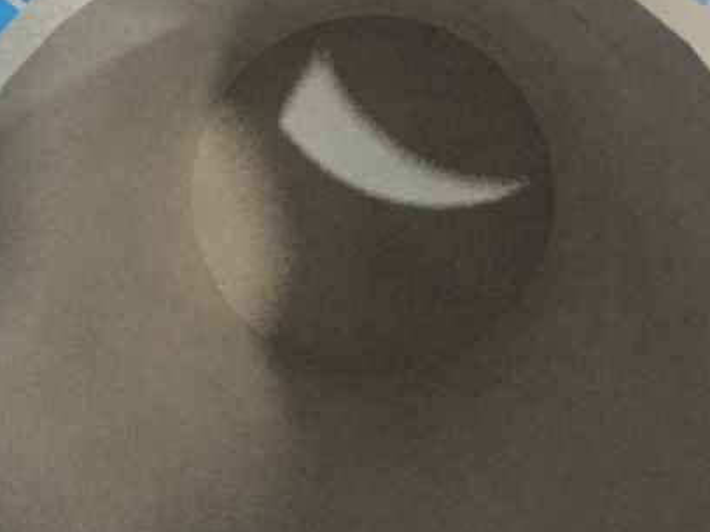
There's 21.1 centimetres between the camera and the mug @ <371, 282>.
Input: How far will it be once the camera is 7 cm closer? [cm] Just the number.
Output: 14.1
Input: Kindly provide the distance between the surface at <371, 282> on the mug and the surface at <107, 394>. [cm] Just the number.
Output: 9.4
